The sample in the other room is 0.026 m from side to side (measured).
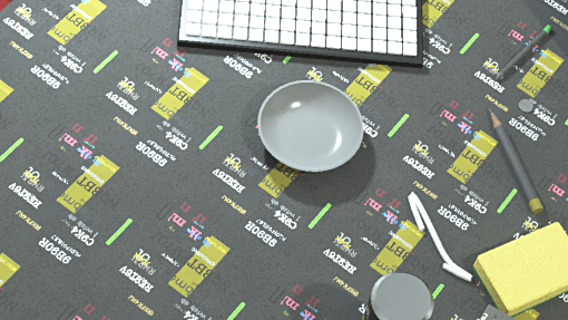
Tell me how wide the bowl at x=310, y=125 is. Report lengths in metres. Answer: 0.12 m
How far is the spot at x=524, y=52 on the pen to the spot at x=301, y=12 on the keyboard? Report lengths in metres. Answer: 0.29 m
